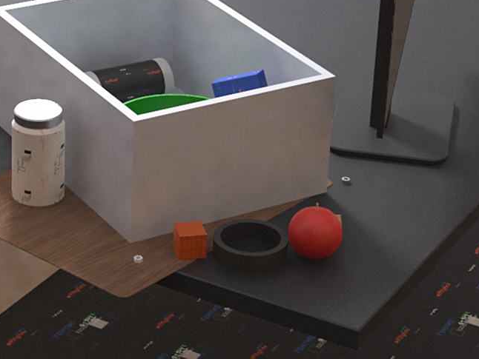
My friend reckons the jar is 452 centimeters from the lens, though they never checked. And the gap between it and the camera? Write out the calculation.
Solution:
Physical span: about 13.9 cm
Endpoints: (38, 100), (38, 207)
Apparent span = 207 - 100 = 107 px
Focal length: about 1850 px
Distance = focal length * physical span / apparent span = 1850 * 13.9 / 107 = 240.3 cm
